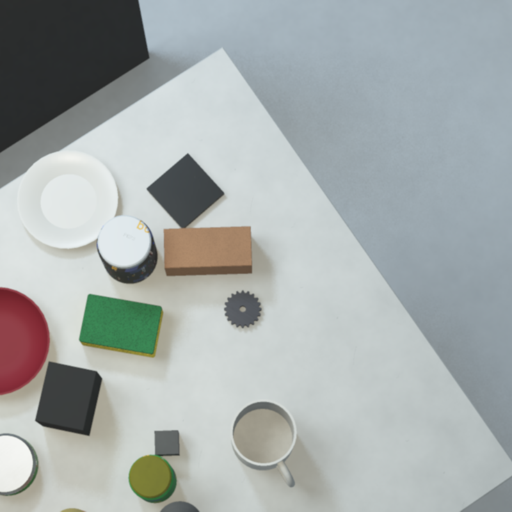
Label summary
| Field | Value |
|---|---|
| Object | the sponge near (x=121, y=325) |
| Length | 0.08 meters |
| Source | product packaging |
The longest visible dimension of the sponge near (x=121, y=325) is 0.08 meters.
